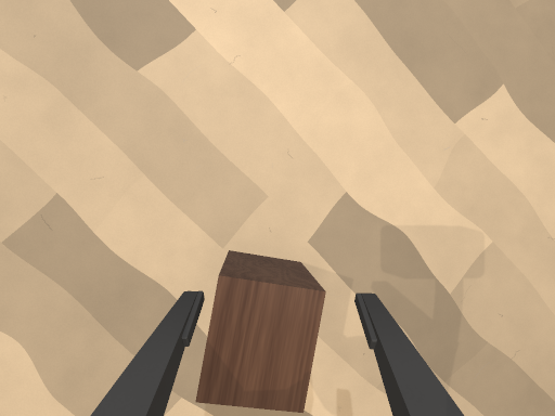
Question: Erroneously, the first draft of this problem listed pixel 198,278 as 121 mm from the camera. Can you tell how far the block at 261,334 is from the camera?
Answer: 119 mm

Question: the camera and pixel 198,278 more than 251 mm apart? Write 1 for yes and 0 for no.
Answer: 0

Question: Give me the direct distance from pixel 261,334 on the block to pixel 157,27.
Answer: 187 mm

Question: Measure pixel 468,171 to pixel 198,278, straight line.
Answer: 202 mm

